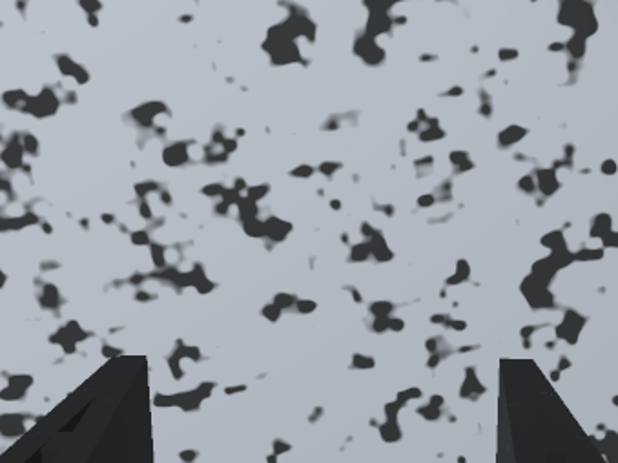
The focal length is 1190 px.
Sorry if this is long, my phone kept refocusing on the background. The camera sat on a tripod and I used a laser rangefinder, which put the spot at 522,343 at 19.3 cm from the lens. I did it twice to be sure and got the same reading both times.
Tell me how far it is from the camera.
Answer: 19.3 cm
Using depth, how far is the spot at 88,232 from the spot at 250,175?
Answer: 2.7 cm
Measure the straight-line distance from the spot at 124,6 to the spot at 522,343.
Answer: 8.2 cm
